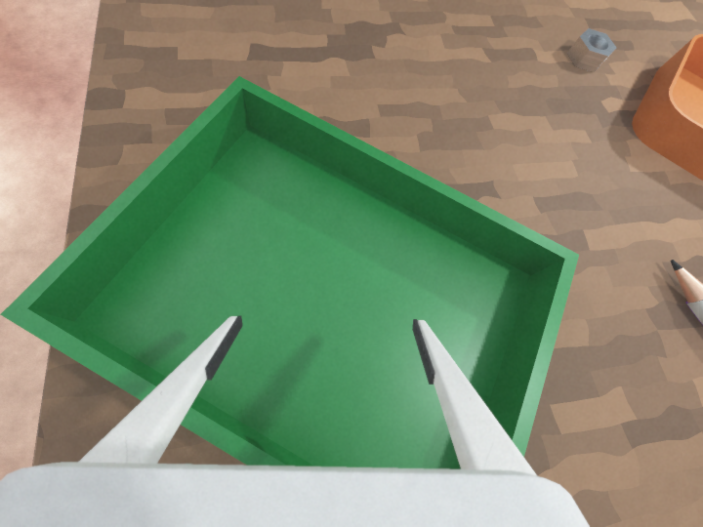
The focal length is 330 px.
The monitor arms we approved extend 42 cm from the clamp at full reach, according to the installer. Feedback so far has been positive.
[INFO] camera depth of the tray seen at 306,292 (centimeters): 20
